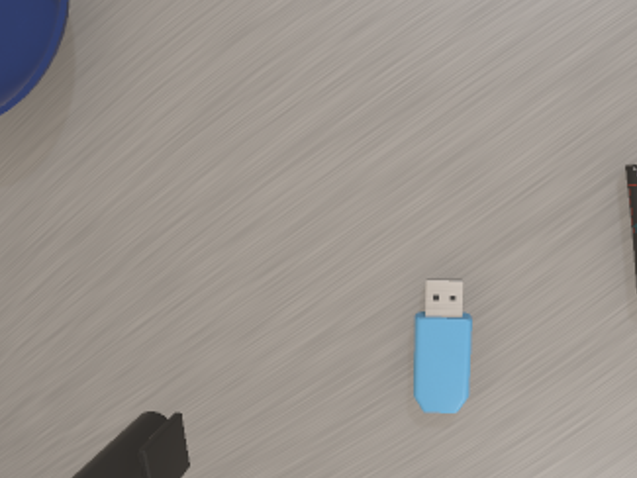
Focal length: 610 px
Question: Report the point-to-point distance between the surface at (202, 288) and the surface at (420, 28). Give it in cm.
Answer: Straight line: 11.6cm.

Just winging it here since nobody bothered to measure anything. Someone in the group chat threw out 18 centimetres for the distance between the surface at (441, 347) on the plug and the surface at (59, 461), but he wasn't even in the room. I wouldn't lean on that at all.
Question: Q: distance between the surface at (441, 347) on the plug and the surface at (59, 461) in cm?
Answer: The distance is about 16.9cm.

